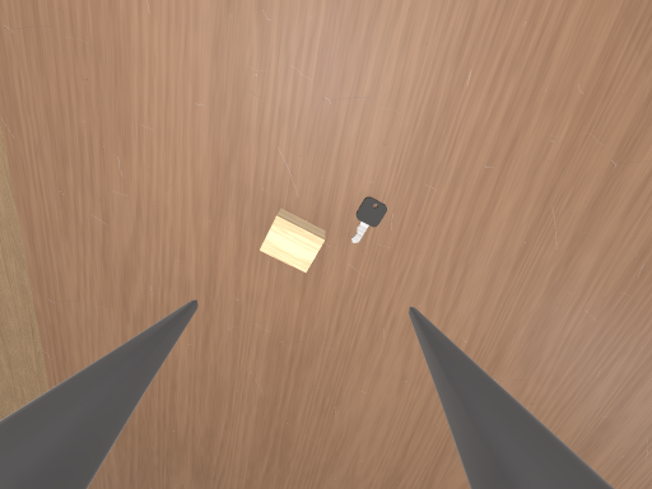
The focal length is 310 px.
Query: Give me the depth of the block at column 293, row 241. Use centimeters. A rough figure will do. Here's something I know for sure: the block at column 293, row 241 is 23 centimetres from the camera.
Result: 23 centimetres
